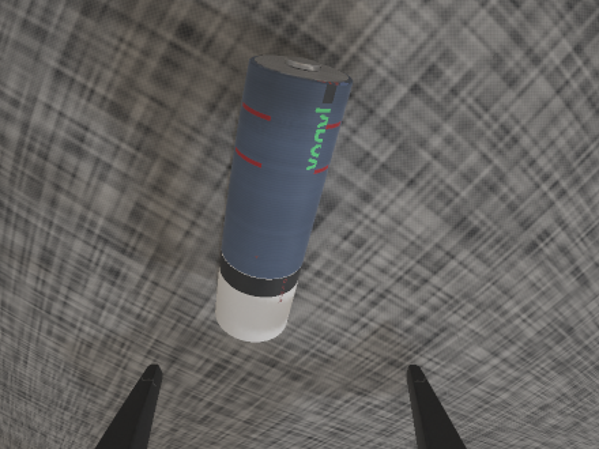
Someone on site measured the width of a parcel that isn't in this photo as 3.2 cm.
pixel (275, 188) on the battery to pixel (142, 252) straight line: 5.8 cm
